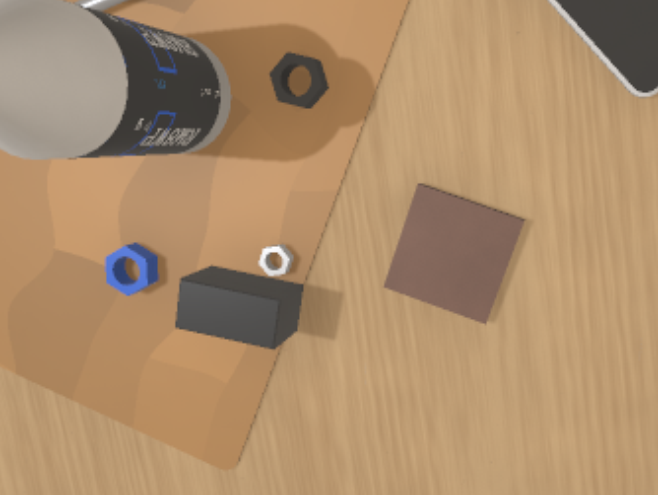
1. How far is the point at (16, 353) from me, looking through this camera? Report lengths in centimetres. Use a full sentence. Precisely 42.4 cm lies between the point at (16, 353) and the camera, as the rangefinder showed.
The range from the camera to the point at (16, 353) is 42.4 cm.
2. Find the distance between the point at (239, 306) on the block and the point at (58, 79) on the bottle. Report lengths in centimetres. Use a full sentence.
As the crow flies, the point at (239, 306) on the block to the point at (58, 79) on the bottle is 13.1 cm.
